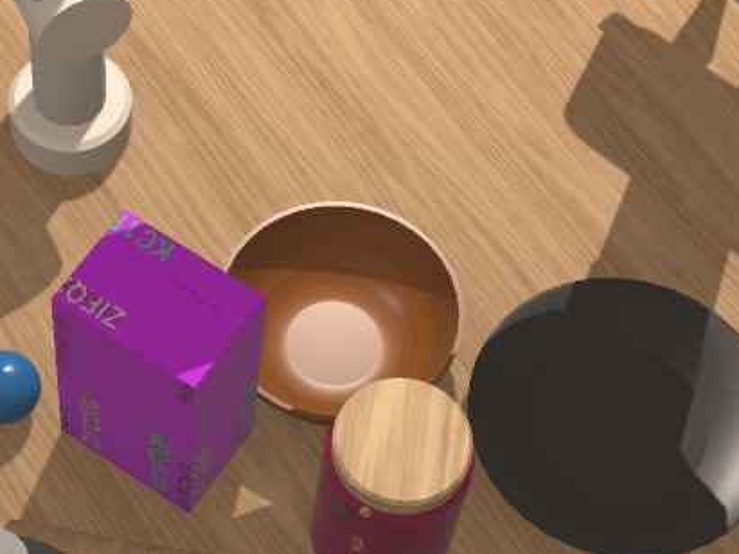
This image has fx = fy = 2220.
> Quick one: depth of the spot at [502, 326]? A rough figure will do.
About 1.31 metres.
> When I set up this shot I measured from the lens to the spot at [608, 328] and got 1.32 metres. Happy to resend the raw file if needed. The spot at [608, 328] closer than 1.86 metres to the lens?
yep
